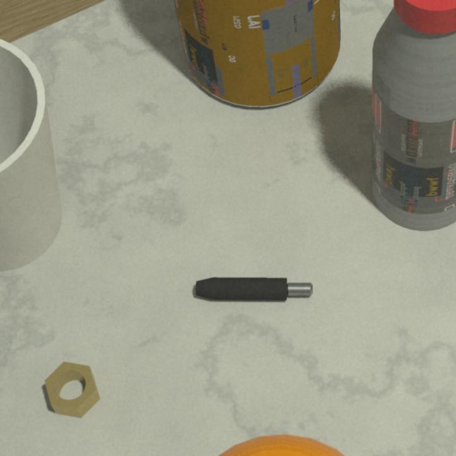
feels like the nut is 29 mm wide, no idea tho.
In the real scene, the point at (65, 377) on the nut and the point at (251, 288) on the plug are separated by 86 mm, point to point.
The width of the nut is 20 mm.
